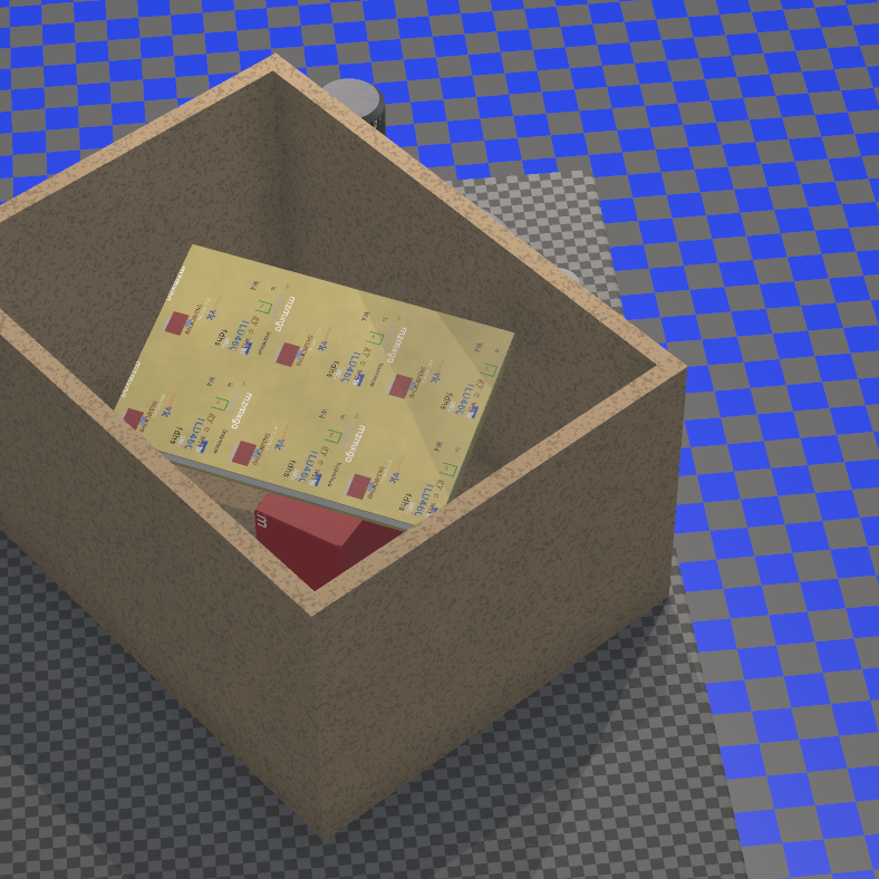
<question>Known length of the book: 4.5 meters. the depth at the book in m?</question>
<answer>1.9 meters</answer>
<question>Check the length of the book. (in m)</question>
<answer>4.5 meters can't be right. It looks like about 0.2 meters.</answer>
